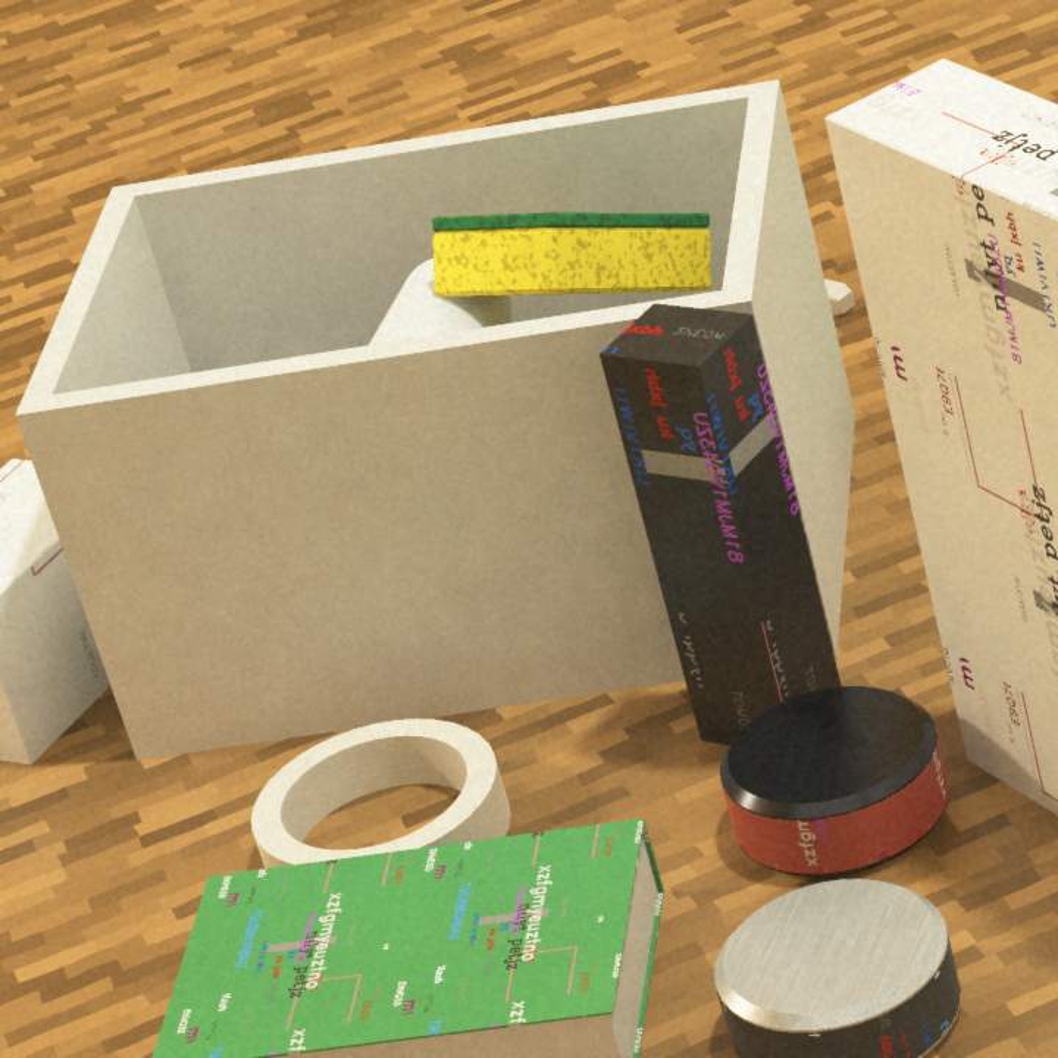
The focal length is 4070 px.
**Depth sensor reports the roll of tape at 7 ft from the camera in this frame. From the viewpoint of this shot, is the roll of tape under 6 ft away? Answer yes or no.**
No

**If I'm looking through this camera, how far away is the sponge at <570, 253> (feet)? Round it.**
7 ft.

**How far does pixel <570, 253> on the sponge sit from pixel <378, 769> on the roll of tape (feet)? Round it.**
I get 1 ft.

